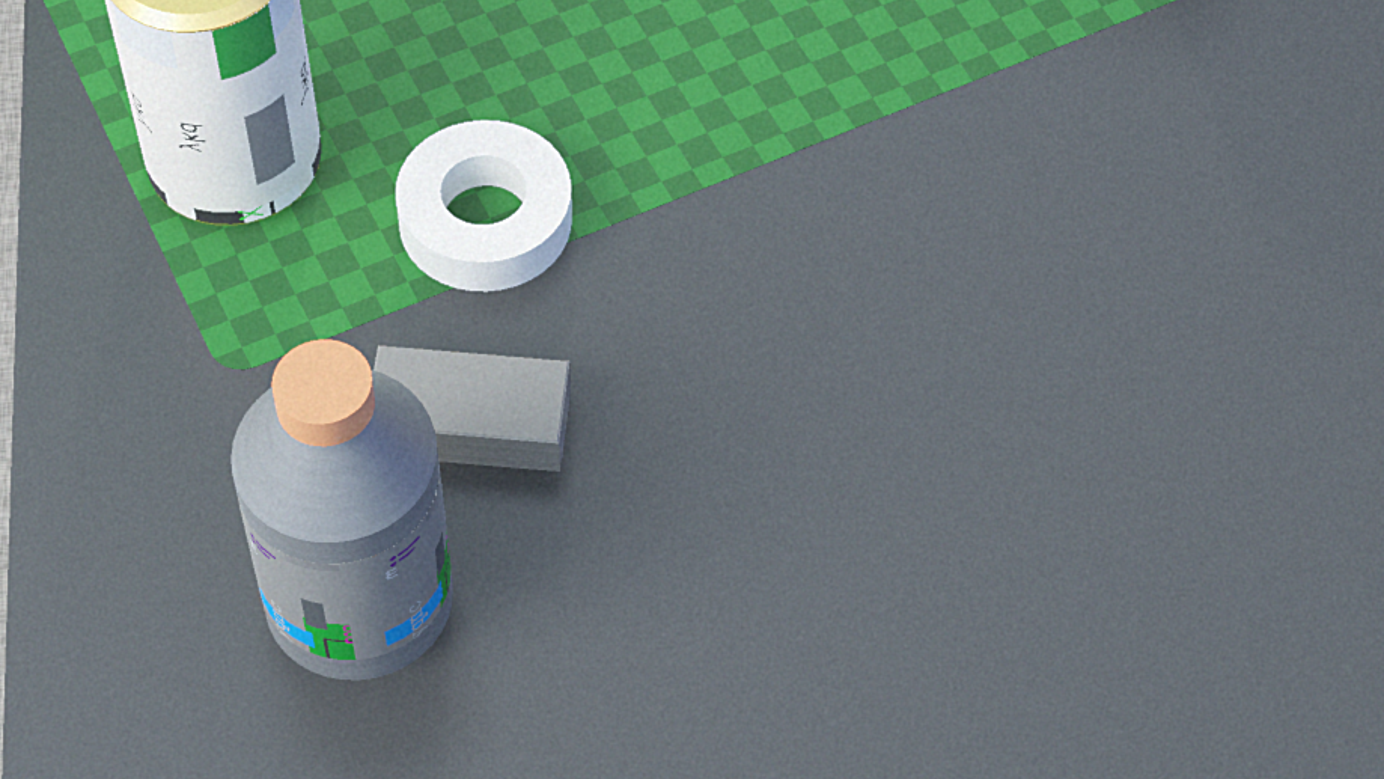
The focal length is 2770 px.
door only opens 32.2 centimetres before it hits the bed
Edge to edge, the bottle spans 6.2 centimetres.
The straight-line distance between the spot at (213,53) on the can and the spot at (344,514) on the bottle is 18.7 centimetres.
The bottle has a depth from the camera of 85 centimetres.
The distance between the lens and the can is 95 centimetres.
